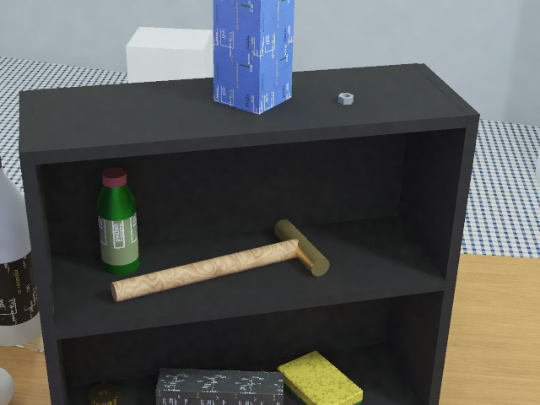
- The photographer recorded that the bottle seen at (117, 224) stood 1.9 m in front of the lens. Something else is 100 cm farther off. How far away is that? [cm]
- 290 cm
